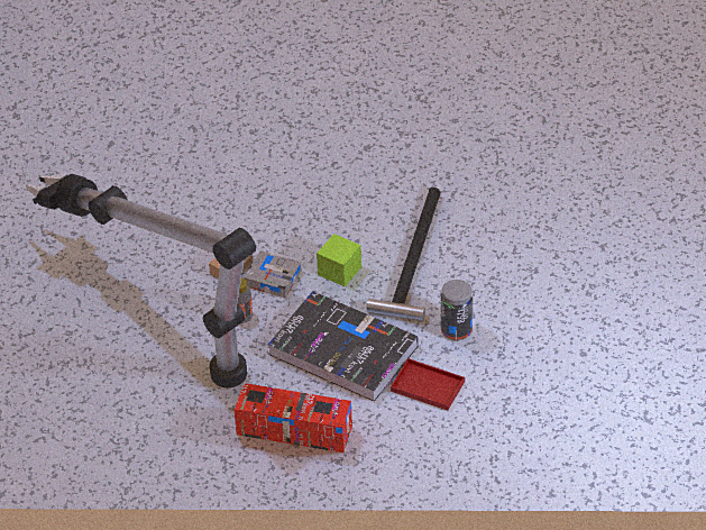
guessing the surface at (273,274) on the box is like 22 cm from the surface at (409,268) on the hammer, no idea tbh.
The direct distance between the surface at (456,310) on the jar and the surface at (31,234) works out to 89 cm.
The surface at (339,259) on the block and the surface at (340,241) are 5 cm apart.
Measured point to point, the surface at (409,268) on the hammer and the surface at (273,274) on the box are 26 cm apart.
